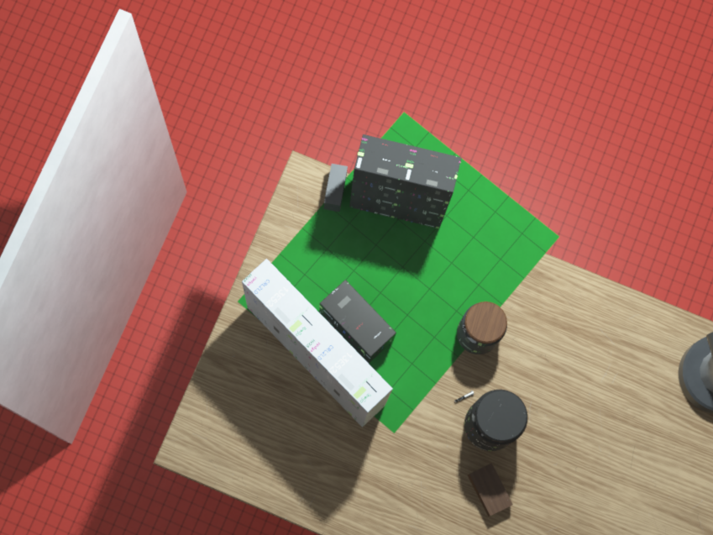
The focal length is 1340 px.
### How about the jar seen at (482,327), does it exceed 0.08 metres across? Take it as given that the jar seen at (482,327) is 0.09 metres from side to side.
Yes

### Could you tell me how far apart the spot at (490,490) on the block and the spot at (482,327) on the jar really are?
0.34 metres

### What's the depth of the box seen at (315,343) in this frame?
2.65 metres

